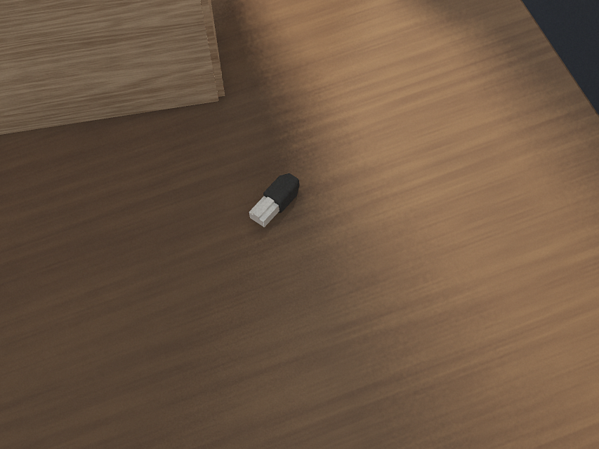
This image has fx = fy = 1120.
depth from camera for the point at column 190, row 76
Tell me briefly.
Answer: The camera is 71.3cm from the point at column 190, row 76.
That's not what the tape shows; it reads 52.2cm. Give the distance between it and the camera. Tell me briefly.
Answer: You said it's 52.2cm.
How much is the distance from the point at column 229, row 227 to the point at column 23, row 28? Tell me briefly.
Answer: It comes to 12.5cm.
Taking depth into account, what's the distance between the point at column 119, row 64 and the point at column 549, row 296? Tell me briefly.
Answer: 21.7cm
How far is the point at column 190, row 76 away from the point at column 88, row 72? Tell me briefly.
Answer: 4.7cm
